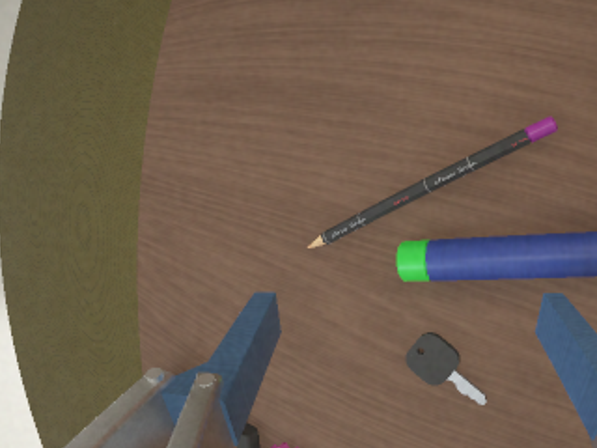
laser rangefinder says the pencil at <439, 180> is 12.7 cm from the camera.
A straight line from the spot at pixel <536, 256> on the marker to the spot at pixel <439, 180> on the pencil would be 4.2 cm long.
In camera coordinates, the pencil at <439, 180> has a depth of 12.7 cm.
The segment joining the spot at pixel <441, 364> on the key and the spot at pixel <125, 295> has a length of 135.1 cm.
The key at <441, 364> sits 13.4 cm from the camera.
